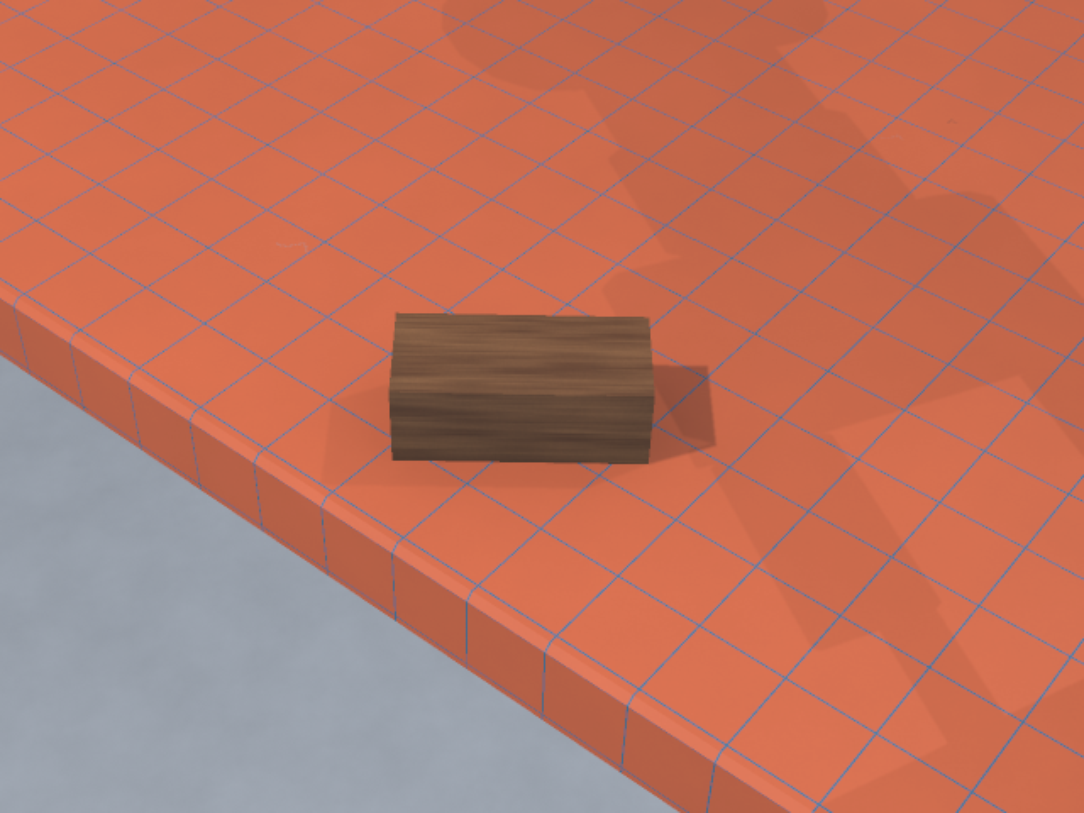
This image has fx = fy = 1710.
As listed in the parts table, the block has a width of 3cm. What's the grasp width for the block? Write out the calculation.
True size ~ 3.0 cm (from the question)
There's nothing to calculate: the width is 3.0 cm.
